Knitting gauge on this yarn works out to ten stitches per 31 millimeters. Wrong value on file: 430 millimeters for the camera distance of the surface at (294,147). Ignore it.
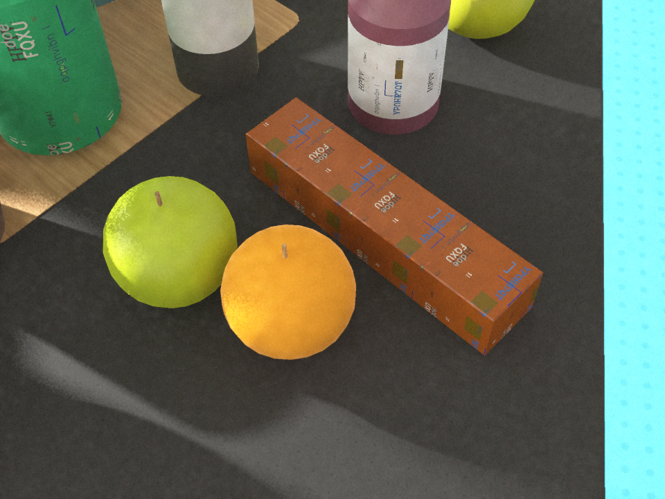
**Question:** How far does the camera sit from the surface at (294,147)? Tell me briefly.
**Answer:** 550 millimeters from the camera.

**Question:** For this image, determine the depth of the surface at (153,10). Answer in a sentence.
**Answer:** It's 685 millimeters away.

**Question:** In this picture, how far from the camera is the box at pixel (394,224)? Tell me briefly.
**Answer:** About 515 millimeters.

